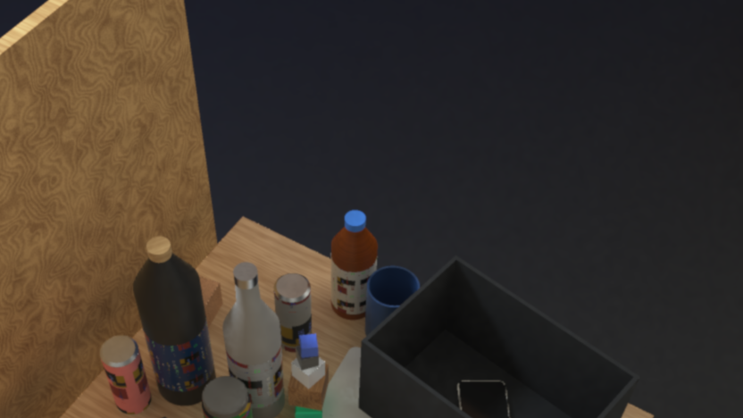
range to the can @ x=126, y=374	4.5 feet
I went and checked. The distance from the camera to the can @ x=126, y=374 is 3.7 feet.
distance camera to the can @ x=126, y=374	3.7 feet
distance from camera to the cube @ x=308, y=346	3.6 feet
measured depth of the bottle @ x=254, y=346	3.5 feet
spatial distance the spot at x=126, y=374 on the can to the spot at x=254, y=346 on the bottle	0.5 feet
